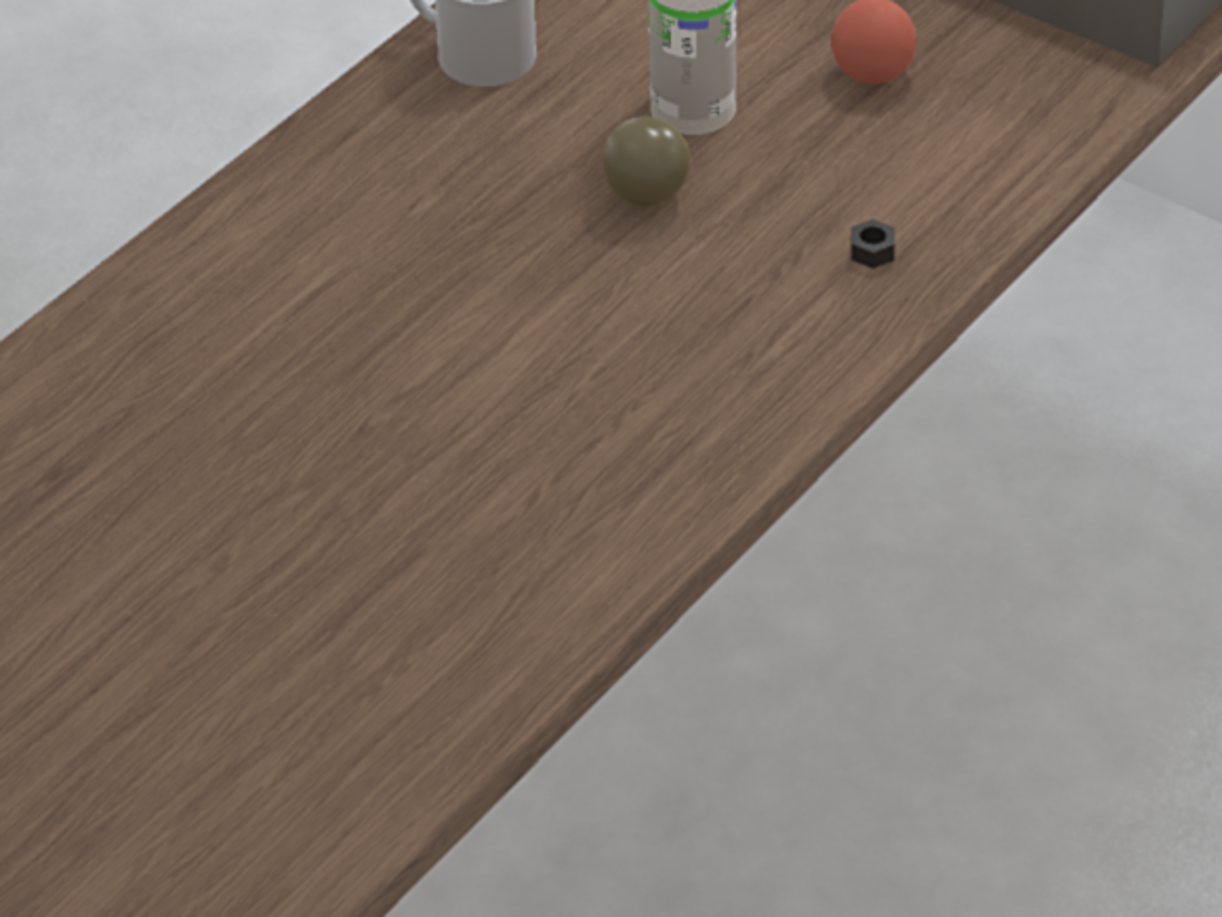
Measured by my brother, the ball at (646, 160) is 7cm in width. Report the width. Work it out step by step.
Real size: about 7.0 cm (your figure)
So the width is 7.0 cm.
